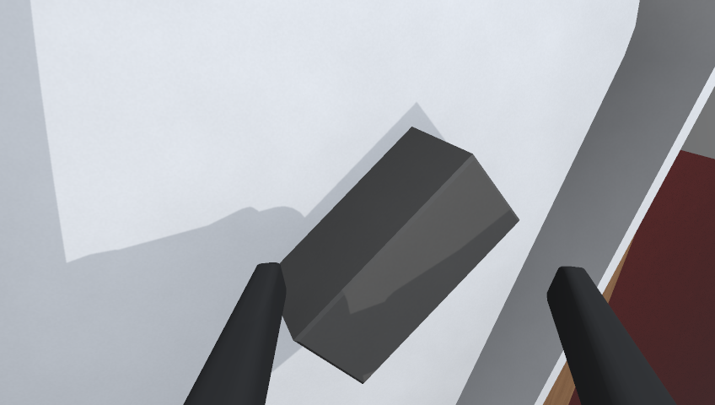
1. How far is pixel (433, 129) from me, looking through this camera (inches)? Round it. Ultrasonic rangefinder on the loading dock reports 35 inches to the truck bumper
6 inches
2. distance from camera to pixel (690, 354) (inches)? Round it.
85 inches
